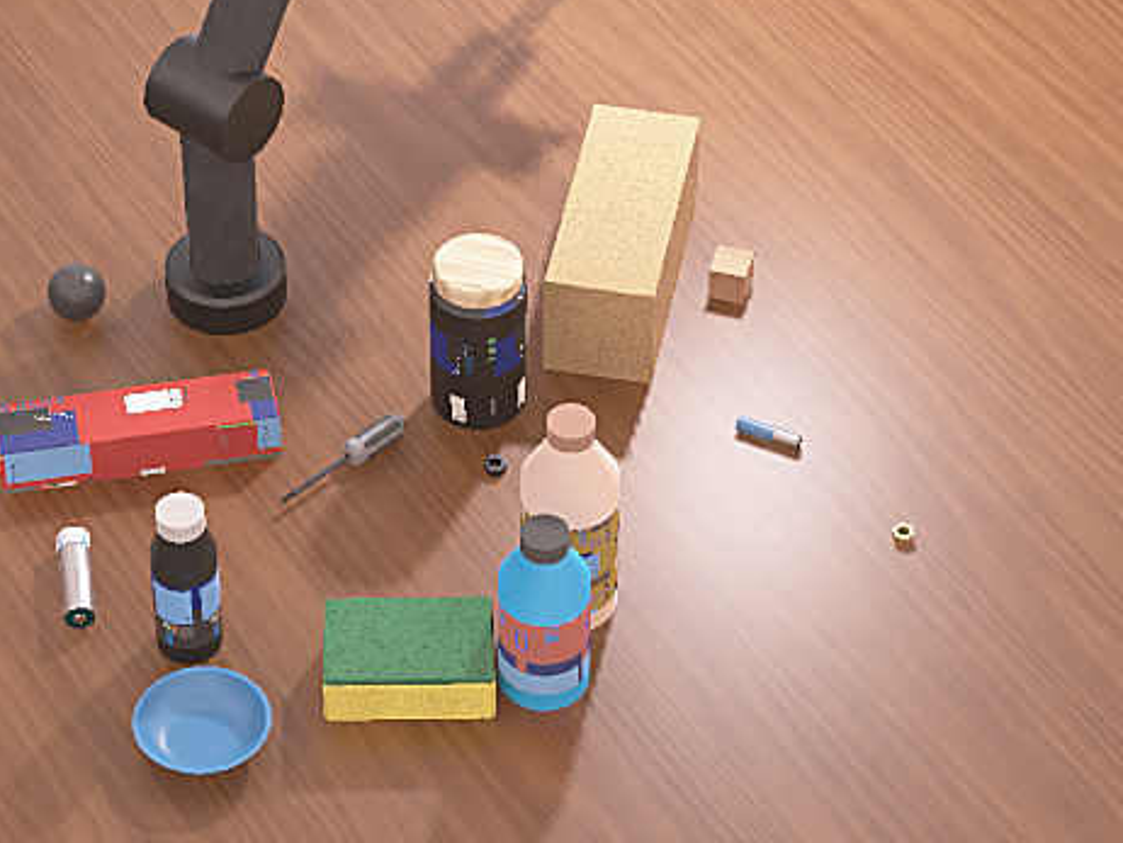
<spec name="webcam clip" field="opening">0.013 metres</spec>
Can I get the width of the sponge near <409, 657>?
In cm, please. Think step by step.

Depth ≈ 256.5 cm
Opposite edges: (324, 658), (492, 658)
Size in pixels = 492 - 324 = 168 px
Focal length ≈ 4170 px
True size = depth · size in pixels / focal length = 256.5 · 168 / 4170 = 10.3 cm
